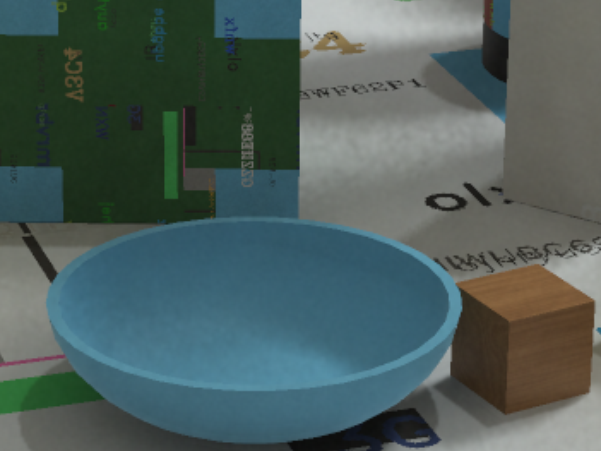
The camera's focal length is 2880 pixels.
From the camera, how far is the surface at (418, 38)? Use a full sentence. The distance from the camera to the surface at (418, 38) is 948 millimeters.
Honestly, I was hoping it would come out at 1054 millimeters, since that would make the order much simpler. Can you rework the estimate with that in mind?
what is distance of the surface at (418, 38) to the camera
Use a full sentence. The z-distance from the camera to the surface at (418, 38) is 948 millimeters.
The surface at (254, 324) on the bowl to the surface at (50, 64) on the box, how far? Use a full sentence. The 3D distance between the surface at (254, 324) on the bowl and the surface at (50, 64) on the box comes to 103 millimeters.
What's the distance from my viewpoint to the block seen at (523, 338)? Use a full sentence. The block seen at (523, 338) has a depth from the camera of 693 millimeters.
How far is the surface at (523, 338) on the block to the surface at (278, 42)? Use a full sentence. A string stretched from the surface at (523, 338) on the block to the surface at (278, 42) would measure 132 millimeters.
